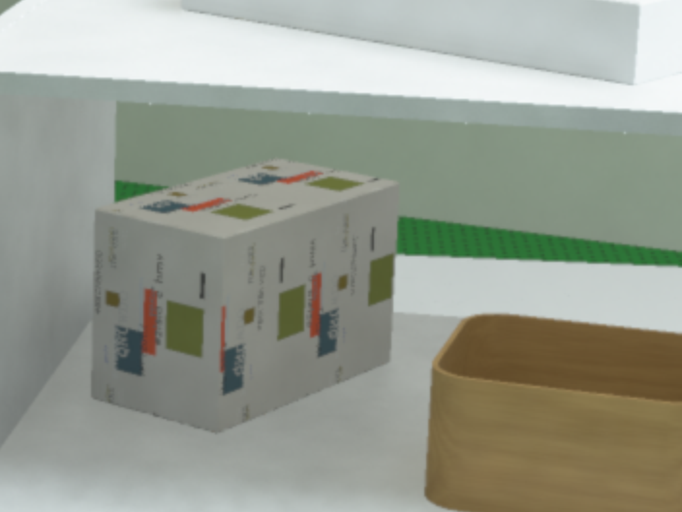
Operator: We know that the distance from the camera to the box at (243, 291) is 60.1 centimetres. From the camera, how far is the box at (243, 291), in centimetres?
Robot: The stated value is 60.1 cm.
